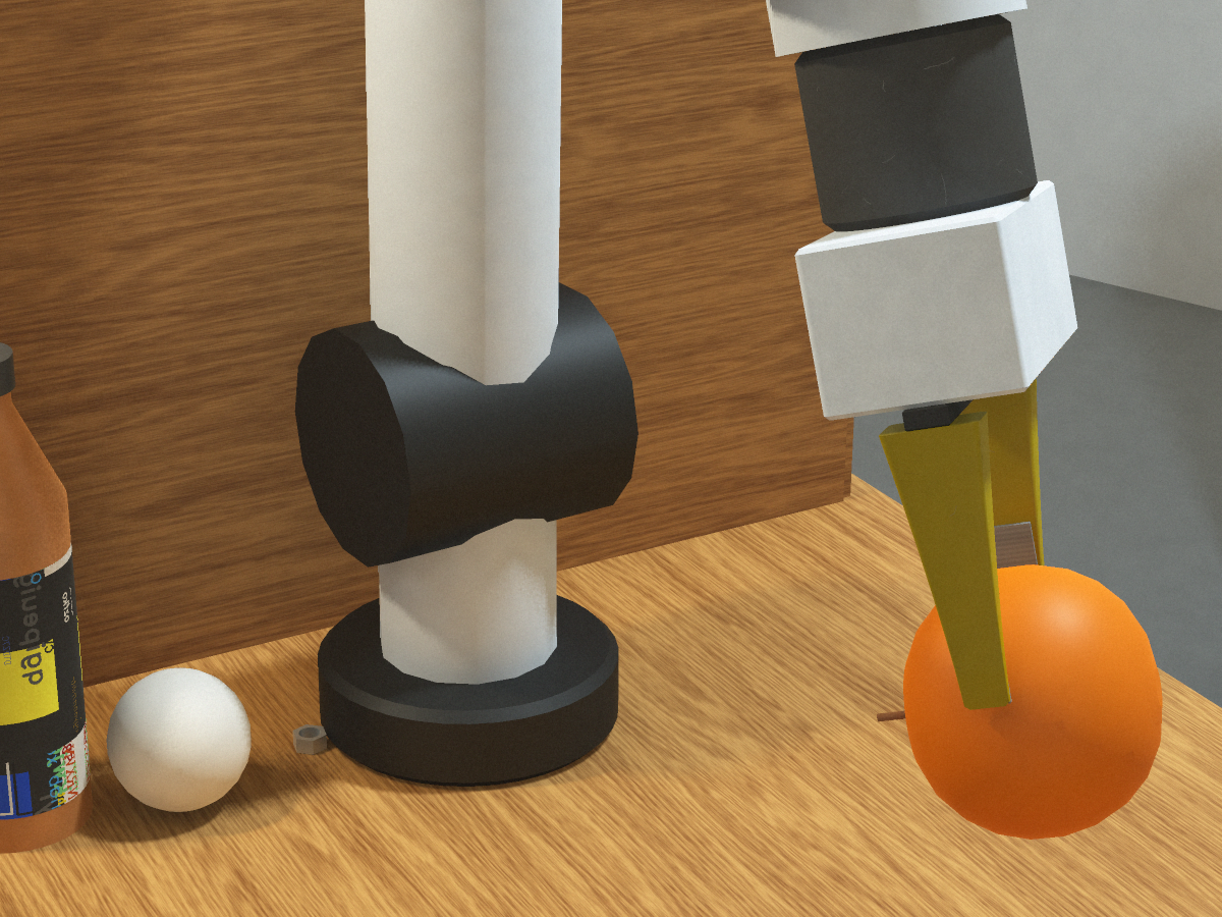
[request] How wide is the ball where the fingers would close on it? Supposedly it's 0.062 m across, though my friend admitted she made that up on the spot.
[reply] about 0.056 m
